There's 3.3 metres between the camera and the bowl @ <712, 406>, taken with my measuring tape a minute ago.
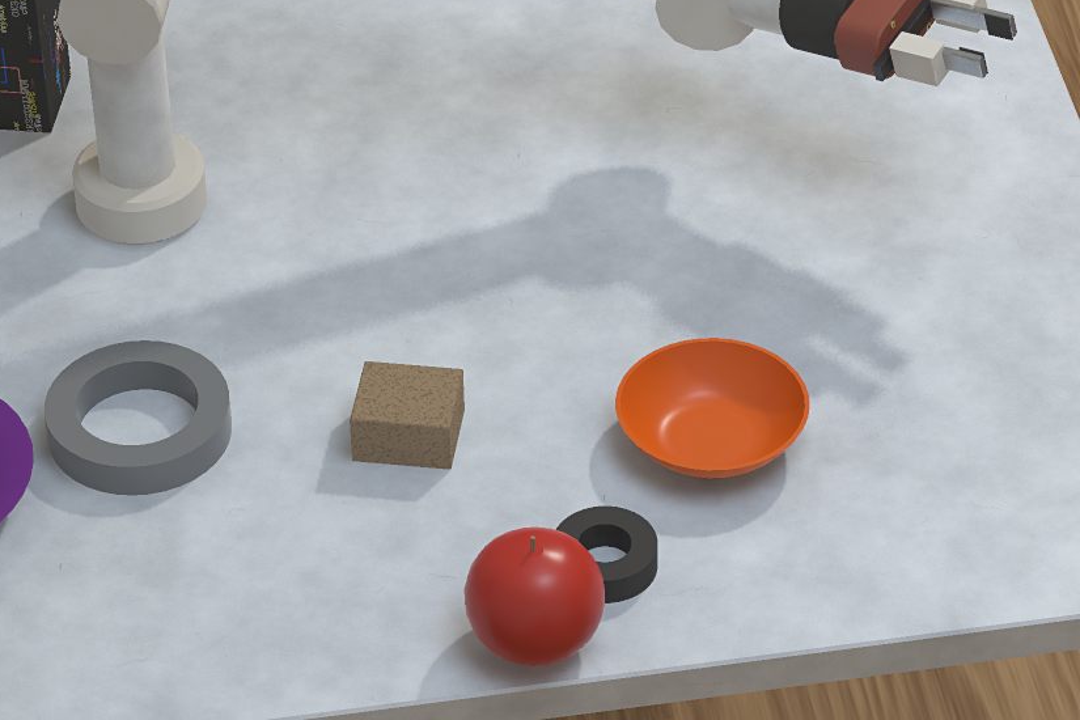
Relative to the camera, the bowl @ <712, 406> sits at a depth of 3.3 metres.
